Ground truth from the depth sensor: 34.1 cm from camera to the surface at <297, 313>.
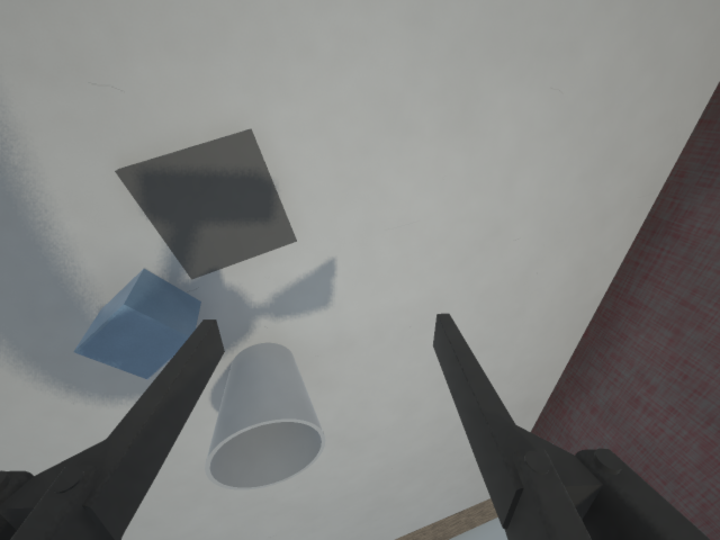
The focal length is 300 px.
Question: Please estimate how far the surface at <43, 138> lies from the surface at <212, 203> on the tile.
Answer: 10.7 cm

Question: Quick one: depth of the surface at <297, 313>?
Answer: 34.1 cm

